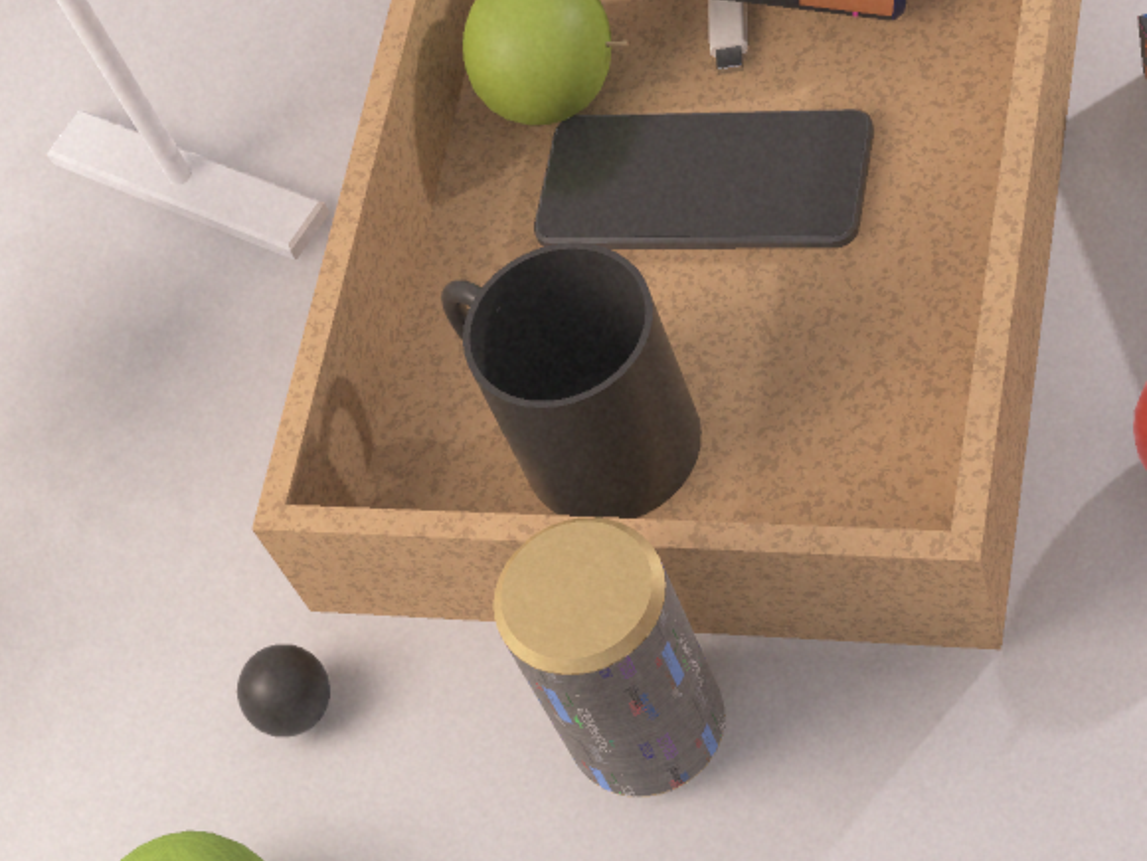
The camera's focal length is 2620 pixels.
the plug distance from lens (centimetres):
122.2
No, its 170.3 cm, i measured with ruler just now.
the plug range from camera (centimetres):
170.3
